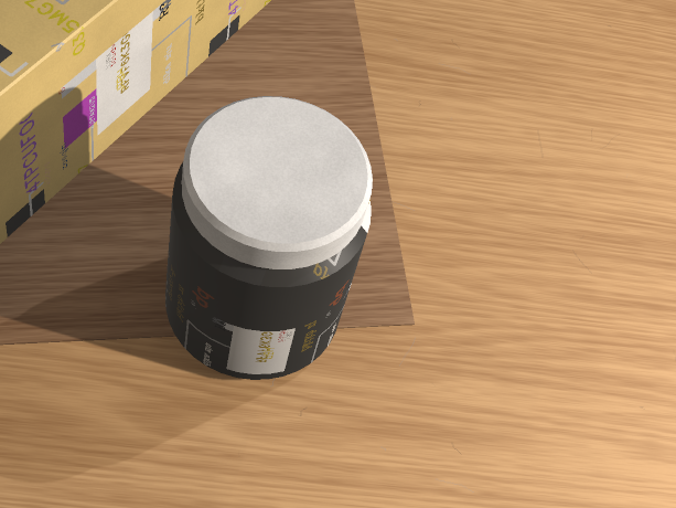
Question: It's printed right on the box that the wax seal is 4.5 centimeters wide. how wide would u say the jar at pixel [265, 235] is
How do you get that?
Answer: Depth ≈ 42.7 cm
Endpoints: (171, 208), (355, 267)
Size in pixels = sqrt((355 - 171)^2 + (267 - 208)^2) = 193 px
Focal length ≈ 1240 px
True size = depth * size in pixels / focal length = 42.7 * 193 / 1240 = 6.6 cm
